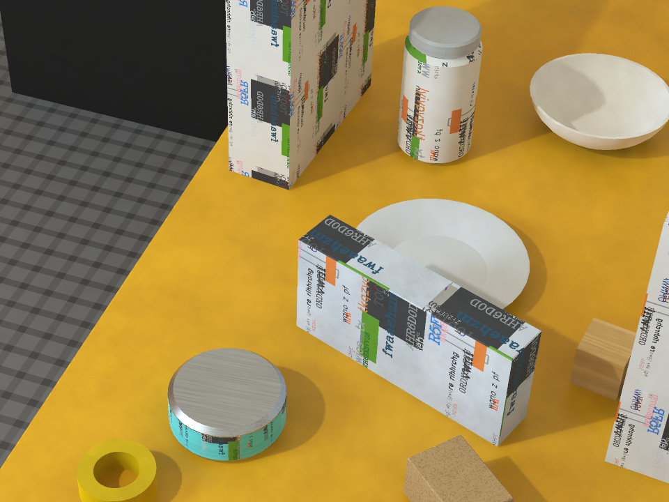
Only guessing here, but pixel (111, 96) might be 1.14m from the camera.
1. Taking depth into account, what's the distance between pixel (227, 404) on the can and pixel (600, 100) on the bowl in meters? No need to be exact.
About 0.53m
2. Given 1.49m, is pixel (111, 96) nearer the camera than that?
No
